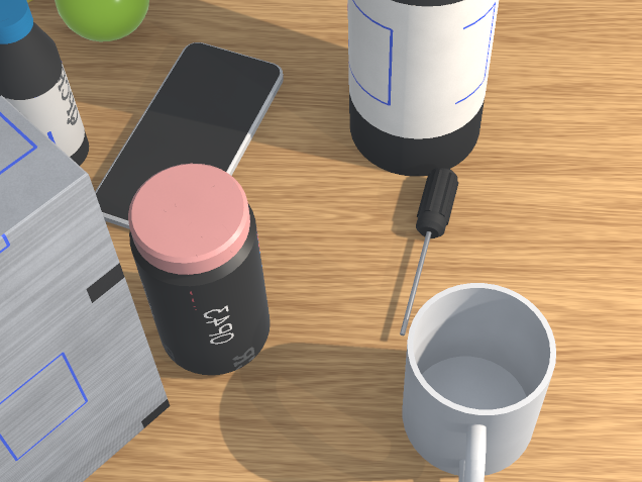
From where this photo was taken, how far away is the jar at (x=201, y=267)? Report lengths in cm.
55 centimeters
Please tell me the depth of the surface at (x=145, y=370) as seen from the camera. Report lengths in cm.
59.2 centimeters
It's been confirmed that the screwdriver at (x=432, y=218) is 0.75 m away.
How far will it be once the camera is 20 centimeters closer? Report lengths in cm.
55 centimeters
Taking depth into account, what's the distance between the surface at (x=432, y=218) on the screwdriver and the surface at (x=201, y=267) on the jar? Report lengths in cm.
20.5 centimeters
